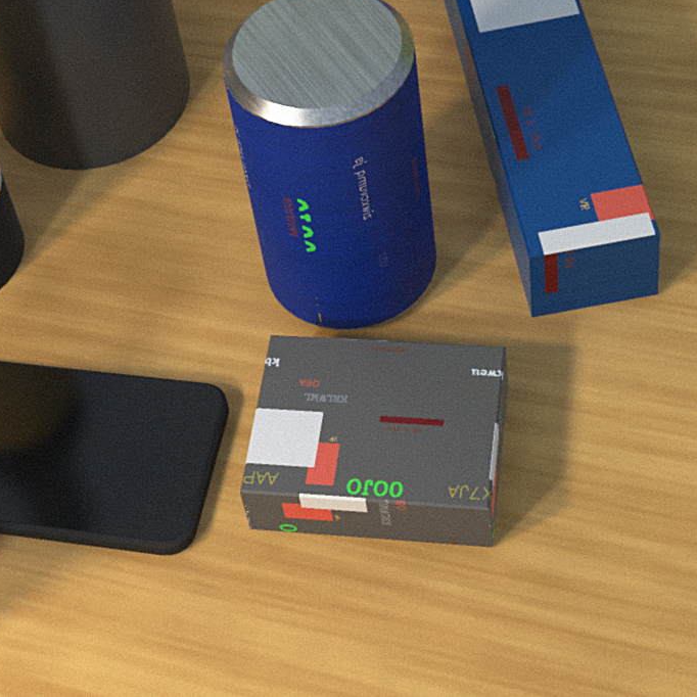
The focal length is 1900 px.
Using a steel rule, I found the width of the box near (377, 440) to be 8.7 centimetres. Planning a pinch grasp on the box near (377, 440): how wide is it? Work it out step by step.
Actual size = 8.7 cm (from the question)
No estimate is needed, so the answer is 8.7 cm.
